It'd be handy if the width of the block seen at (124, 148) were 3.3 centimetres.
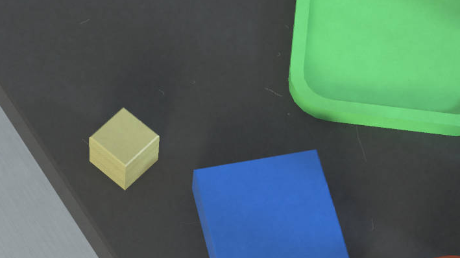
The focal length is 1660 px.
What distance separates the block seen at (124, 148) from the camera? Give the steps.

Actual span ≈ 3.5 cm
Edges: (100, 128), (148, 168)
Span in the image = √((148 − 100)² + (168 − 128)²) = 62 px
Depth = focal length × actual span / span in the image = 1660 × 3.5 / 62 = 93.7 cm
